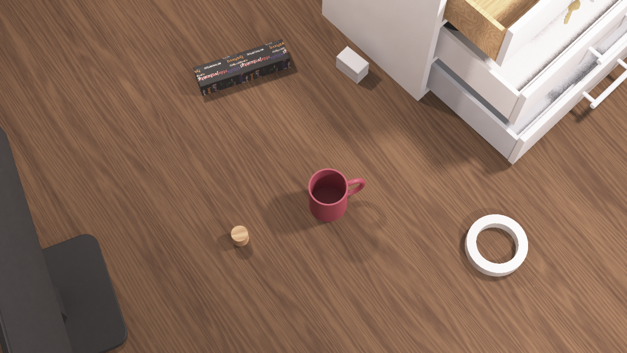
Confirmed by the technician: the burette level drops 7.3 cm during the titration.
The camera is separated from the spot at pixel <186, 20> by 179 cm.
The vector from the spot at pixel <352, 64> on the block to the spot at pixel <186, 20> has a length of 36 cm.
